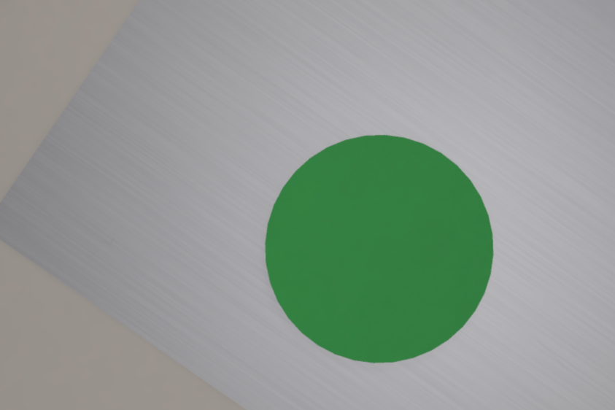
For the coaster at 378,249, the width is 90 mm.
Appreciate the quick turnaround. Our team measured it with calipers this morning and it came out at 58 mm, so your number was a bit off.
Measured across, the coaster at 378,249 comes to 58 mm.
